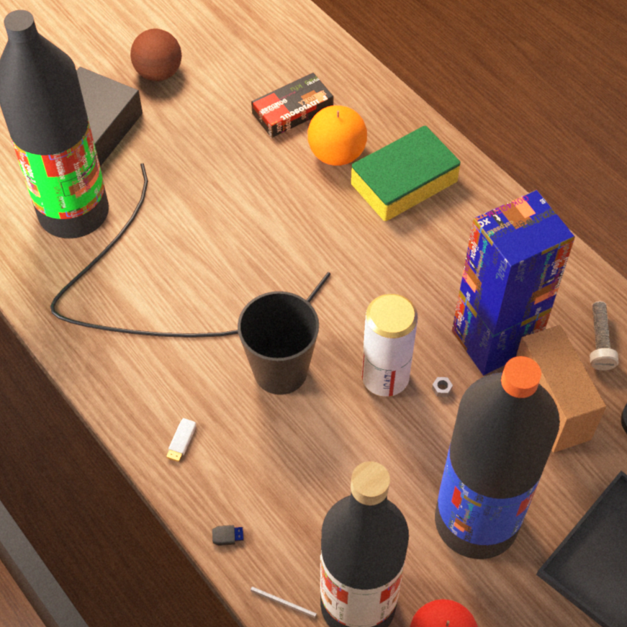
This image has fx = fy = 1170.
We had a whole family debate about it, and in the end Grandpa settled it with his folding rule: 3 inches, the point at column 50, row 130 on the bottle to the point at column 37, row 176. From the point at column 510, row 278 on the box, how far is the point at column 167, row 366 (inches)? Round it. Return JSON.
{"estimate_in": 15}

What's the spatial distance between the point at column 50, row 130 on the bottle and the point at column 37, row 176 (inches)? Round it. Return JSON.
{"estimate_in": 3}

